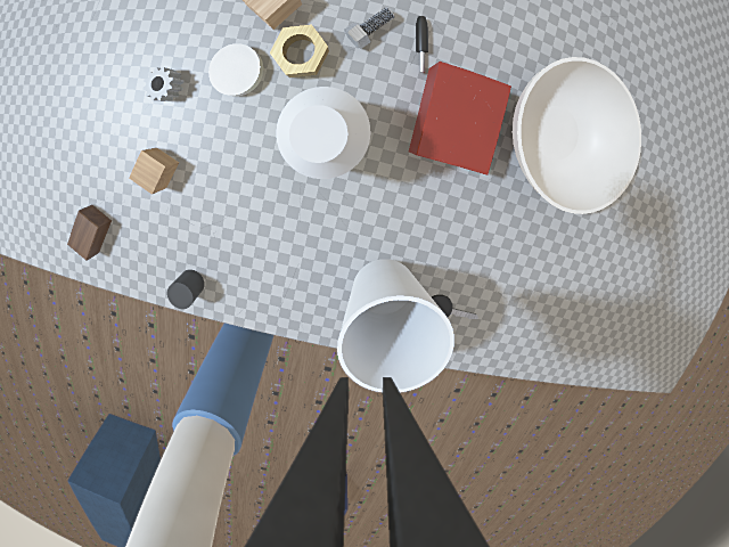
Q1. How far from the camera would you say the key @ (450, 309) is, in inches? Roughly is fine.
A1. 14 inches.

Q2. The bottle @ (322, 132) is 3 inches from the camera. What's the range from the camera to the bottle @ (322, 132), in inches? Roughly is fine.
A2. 3 inches.

